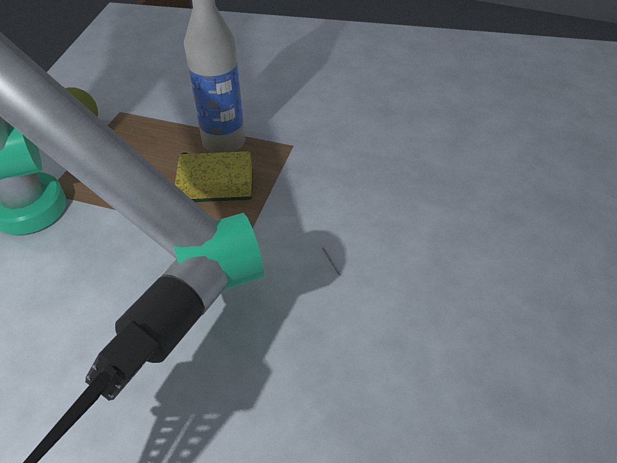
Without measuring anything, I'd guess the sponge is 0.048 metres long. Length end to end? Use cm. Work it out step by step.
Distance from the camera ≈ 78.9 cm
Edges: (175, 178), (251, 175)
Span in pixels = sqrt((251 - 175)^2 + (178 - 175)^2) = 76 px
Focal length ≈ 520 px
Real span = distance from the camera * span in pixels / focal length = 78.9 * 76 / 520 = 11.5 cm
